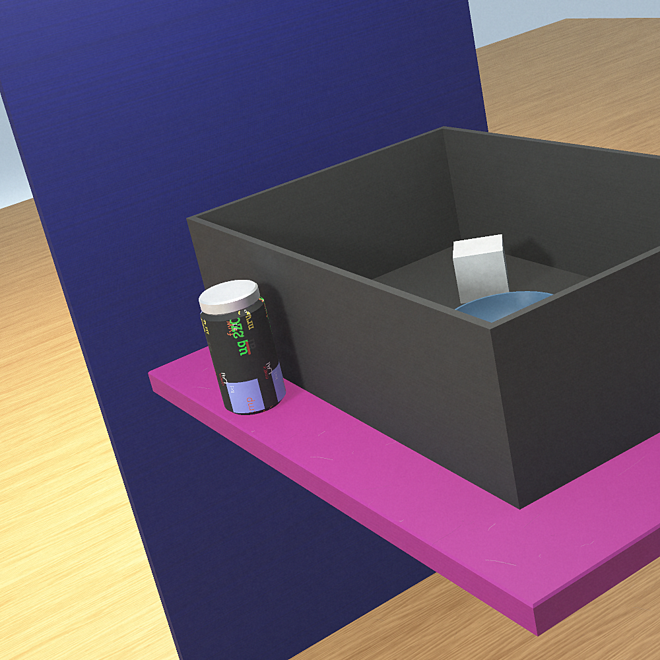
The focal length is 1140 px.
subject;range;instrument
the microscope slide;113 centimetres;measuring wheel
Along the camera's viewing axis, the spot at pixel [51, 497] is 263 centimetres out.
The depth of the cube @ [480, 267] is 139 centimetres.
